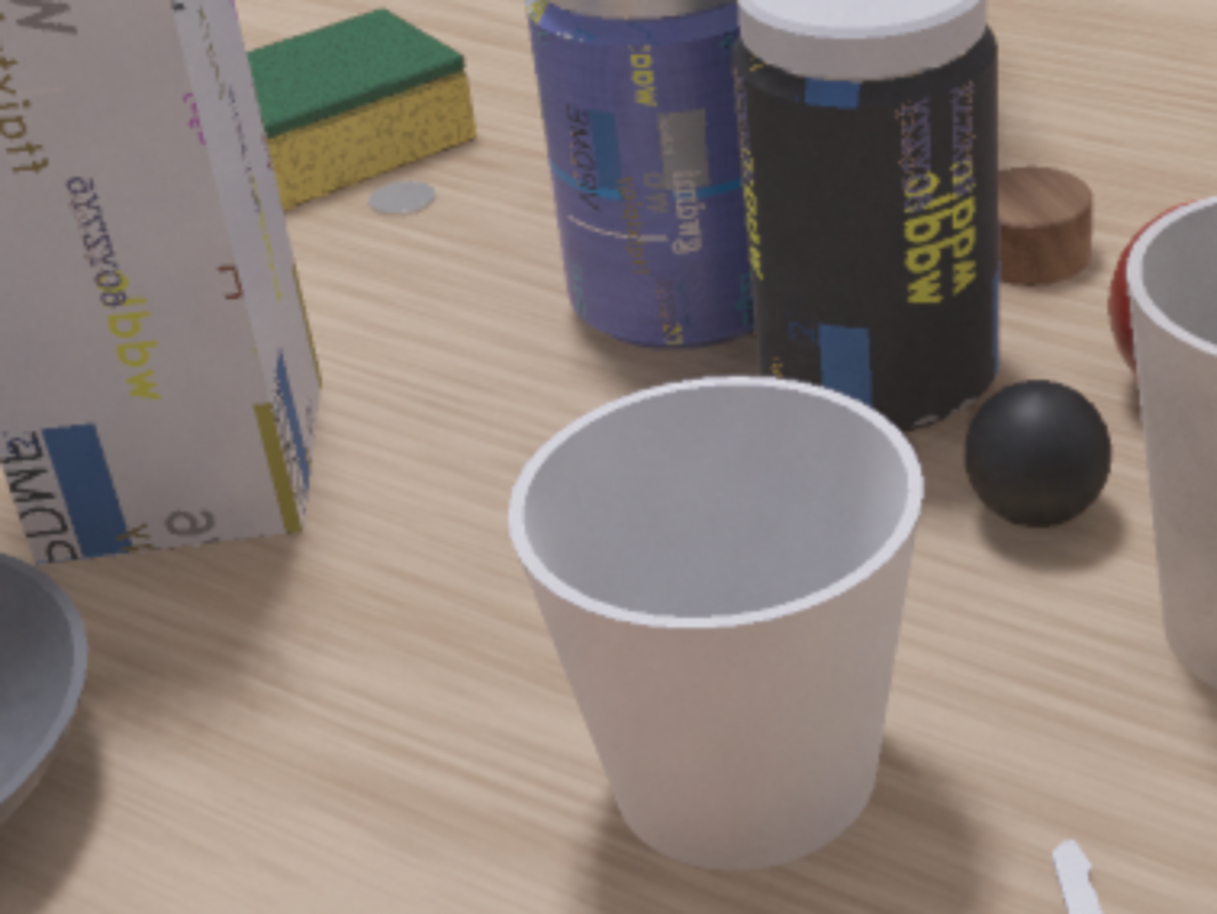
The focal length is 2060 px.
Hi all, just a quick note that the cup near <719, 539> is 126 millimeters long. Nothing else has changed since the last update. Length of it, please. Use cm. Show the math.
Actual span ≈ 12.6 cm (your figure)
There's nothing to calculate: the length is 12.6 cm.
